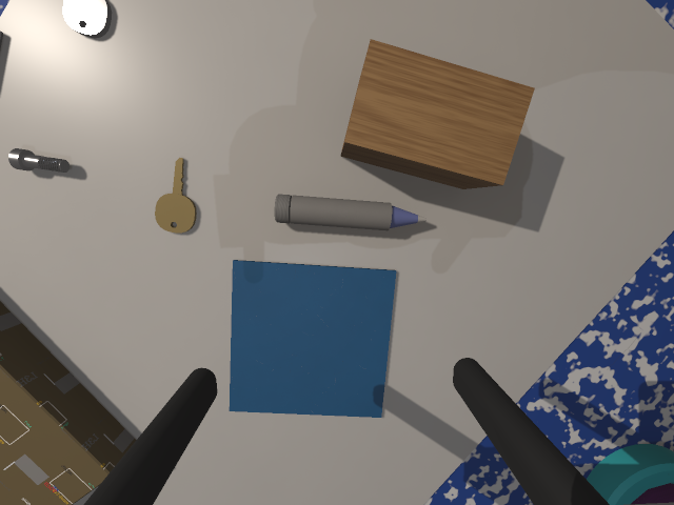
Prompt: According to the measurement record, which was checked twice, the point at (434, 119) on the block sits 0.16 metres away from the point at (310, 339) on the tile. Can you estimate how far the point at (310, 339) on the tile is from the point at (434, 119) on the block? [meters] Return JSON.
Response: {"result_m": 0.16}

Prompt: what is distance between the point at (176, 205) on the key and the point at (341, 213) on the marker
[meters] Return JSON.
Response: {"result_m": 0.109}

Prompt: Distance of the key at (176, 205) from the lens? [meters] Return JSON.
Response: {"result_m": 0.208}

